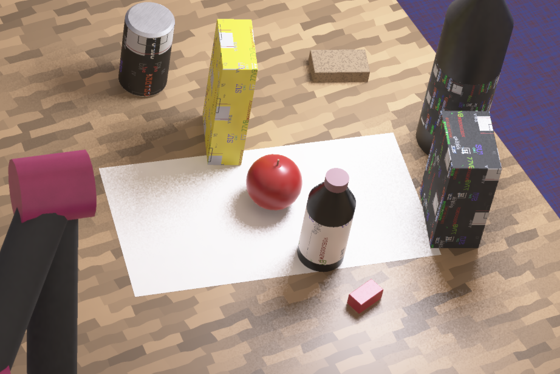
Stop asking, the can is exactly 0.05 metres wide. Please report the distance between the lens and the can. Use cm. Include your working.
Actual span = 5.0 cm (given)
Opposite edges: (121, 46), (170, 52)
Span in pixels = sqrt((170 - 121)**2 + (52 - 46)**2) = 49 px
Focal length ~ 2300 px
Depth = focal length * actual span / span in pixels = 2300 * 5.0 / 49 = 234.7 cm
